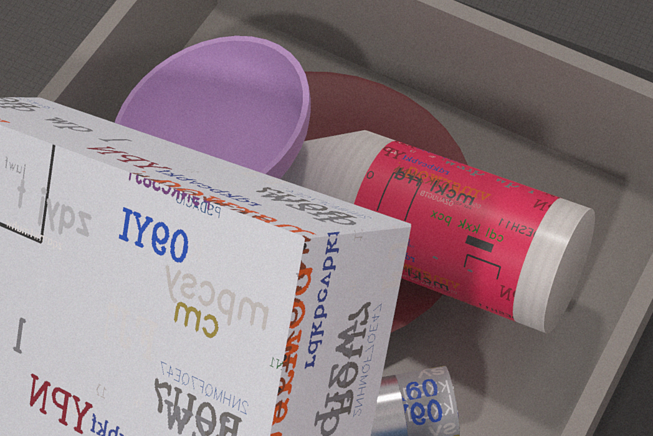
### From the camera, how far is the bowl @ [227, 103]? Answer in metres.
0.7 m

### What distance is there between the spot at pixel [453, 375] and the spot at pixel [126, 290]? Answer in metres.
0.235 m

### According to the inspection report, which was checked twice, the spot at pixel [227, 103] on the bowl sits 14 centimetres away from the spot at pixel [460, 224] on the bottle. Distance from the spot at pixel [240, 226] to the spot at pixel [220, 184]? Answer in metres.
0.041 m

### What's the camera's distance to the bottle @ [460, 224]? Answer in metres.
0.632 m

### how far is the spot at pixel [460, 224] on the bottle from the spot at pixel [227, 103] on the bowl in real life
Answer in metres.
0.14 m

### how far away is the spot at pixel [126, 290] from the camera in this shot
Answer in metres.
0.49 m

